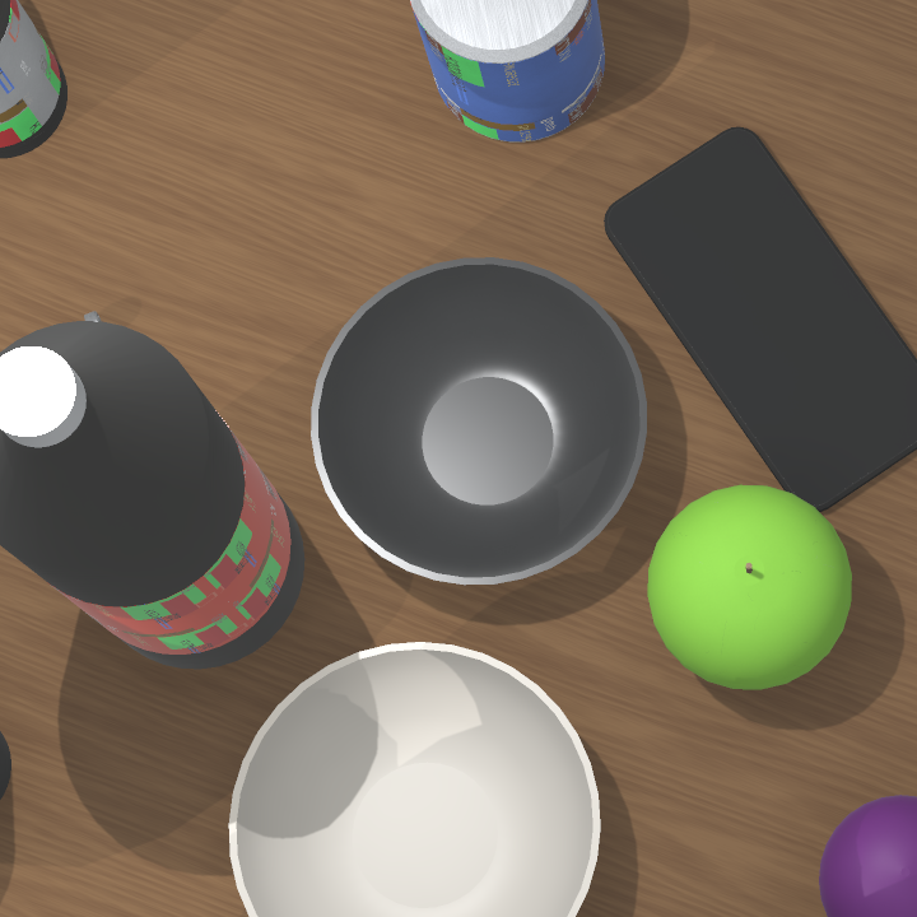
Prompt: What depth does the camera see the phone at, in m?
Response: 1.346

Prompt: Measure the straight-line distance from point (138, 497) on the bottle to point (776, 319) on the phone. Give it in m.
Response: 0.349

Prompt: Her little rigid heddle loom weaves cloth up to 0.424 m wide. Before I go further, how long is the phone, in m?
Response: 0.16

